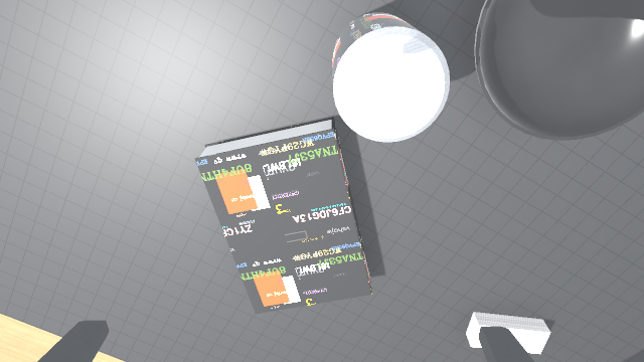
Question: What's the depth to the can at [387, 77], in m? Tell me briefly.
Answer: About 0.267m from the camera.

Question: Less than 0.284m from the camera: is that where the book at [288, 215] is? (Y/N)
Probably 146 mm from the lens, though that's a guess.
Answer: N.

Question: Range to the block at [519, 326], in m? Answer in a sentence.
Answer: I'd say 0.476m.

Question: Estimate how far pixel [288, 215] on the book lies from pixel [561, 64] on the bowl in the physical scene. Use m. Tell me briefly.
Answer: approx 0.271m

